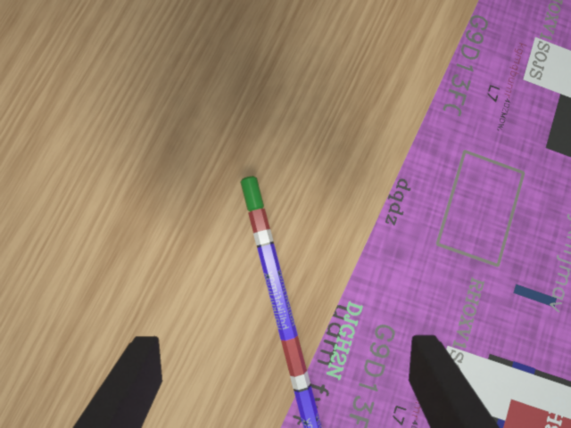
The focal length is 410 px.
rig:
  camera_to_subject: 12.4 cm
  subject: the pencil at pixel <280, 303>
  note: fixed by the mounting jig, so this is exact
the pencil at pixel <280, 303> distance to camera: 12.4 cm
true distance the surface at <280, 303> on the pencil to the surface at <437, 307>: 5.3 cm
